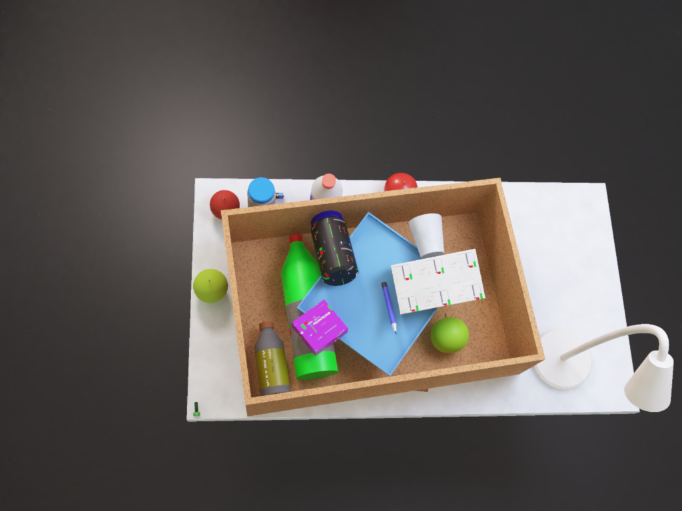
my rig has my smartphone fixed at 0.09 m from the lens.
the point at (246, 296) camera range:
1.71 m
